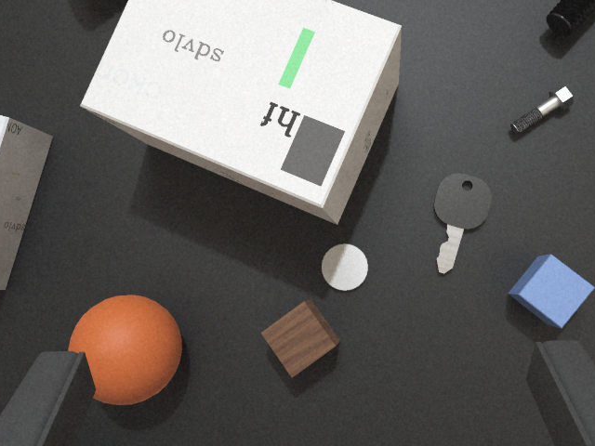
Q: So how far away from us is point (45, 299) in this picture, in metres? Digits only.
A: 0.245
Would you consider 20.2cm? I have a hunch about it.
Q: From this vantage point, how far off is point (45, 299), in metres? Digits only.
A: 0.245
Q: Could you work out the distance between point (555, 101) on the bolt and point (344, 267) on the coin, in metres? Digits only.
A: 0.101
